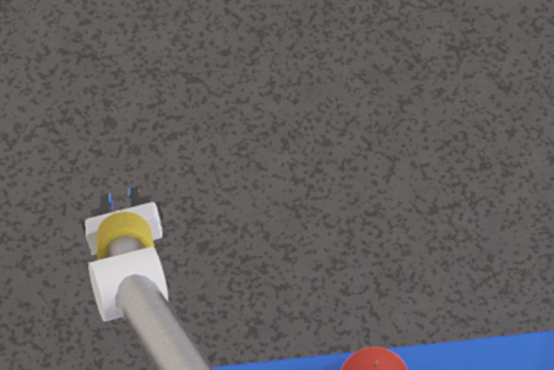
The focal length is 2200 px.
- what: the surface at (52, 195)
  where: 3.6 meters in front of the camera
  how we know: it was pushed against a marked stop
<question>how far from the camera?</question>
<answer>3.6 meters</answer>
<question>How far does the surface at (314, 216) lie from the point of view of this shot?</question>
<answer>about 3.59 meters</answer>
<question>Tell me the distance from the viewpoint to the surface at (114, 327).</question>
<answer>about 3.46 meters</answer>
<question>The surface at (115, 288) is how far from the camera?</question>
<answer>about 2.19 meters</answer>
